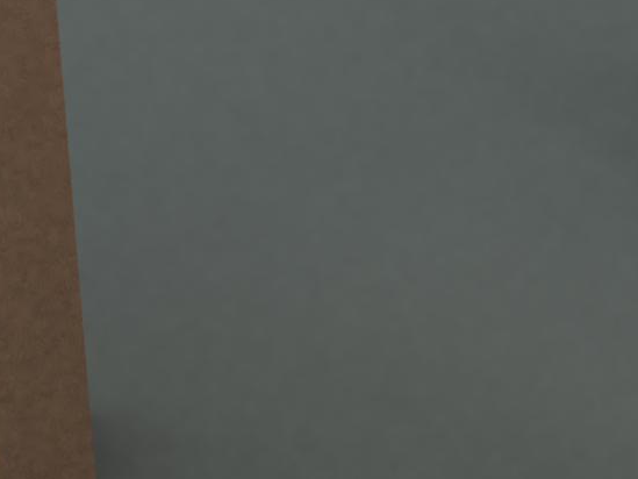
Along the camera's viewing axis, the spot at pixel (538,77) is 3.48 m out.
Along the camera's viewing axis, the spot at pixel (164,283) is 2.93 m out.
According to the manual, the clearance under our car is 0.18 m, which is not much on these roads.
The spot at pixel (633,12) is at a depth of 3.71 m.
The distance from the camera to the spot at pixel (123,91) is 3.49 m.
